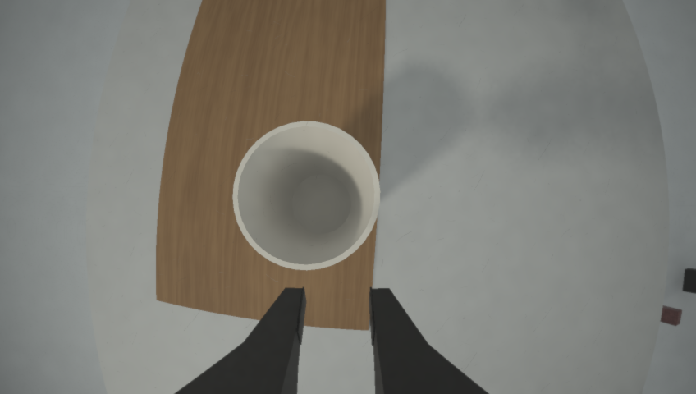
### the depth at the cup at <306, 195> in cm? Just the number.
25.8

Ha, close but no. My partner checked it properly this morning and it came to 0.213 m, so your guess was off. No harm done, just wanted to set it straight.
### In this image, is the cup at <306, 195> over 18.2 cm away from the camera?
yep

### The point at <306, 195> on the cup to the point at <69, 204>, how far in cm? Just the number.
136.9

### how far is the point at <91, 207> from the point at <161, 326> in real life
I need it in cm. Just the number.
12.9

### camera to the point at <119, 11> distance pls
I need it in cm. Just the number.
100.4

